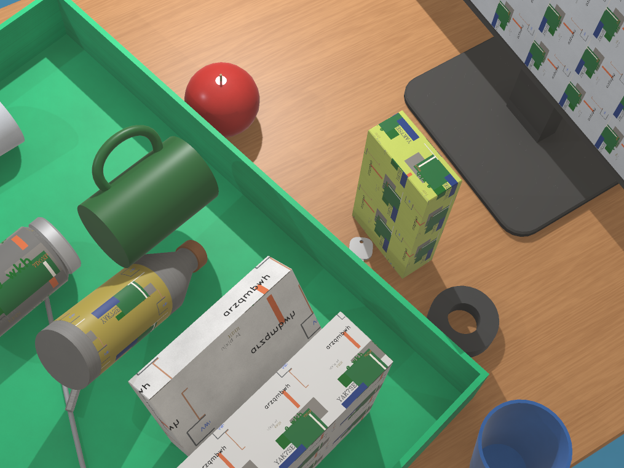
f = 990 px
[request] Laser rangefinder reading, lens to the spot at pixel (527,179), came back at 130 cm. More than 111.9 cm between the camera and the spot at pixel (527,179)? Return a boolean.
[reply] True
